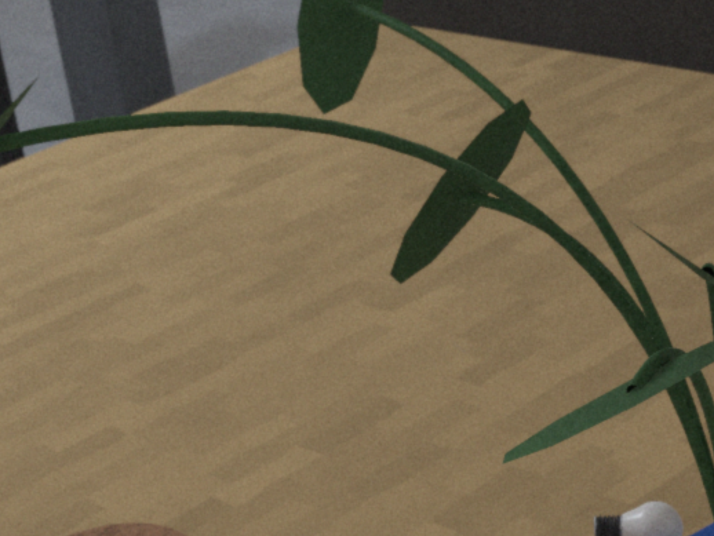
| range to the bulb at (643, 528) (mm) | 801 |
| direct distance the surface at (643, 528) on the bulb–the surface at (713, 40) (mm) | 630 |
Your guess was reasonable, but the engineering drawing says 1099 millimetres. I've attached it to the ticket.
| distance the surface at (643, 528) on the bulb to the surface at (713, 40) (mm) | 1099 |
